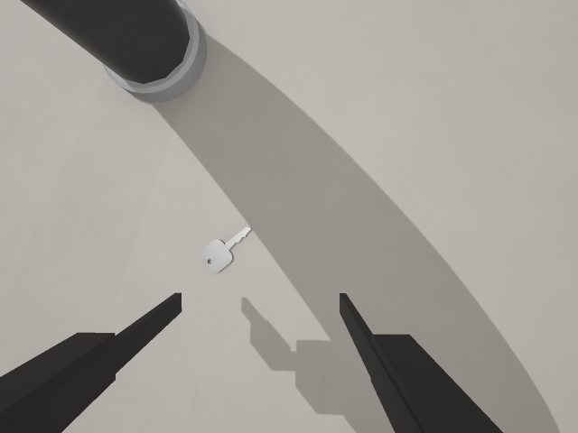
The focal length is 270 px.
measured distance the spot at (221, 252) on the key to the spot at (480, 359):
22.2 centimeters
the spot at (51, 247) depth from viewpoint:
24.8 centimeters
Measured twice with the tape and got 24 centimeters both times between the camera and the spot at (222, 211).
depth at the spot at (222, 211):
24 centimeters
